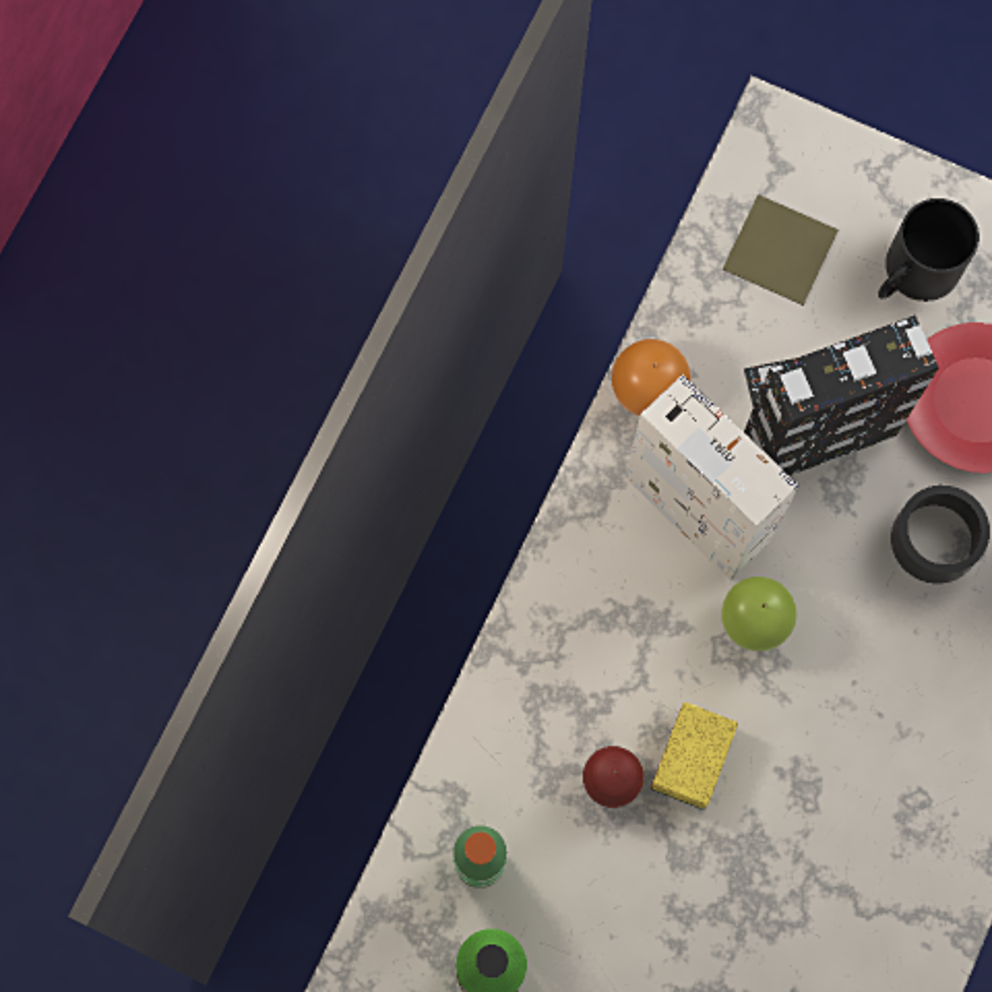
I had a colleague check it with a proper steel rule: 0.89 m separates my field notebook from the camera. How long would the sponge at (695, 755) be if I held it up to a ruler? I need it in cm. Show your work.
Depth ≈ 233.5 cm
Opposite edges: (678, 798), (710, 713)
Apparent size = √((710 - 678)² + (798 - 713)²) = 91 px
Focal length ≈ 2300 px
Real size = depth × apparent size / focal length = 233.5 × 91 / 2300 = 9.2 cm
